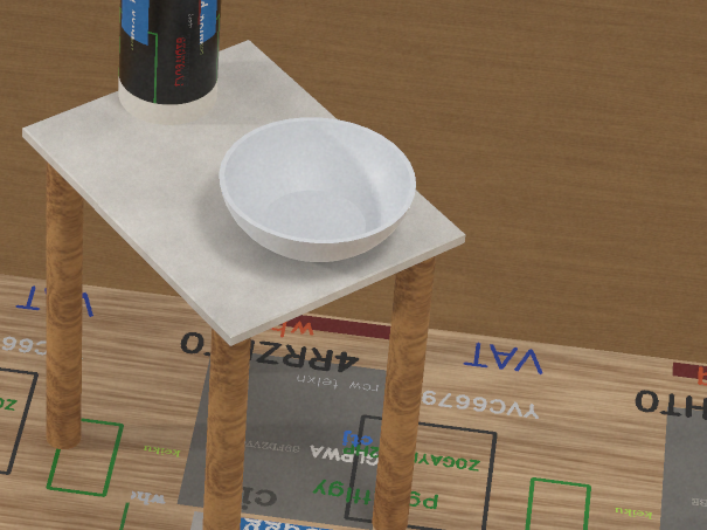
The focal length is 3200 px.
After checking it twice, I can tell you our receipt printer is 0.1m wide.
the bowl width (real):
0.11m
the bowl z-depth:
1.82m
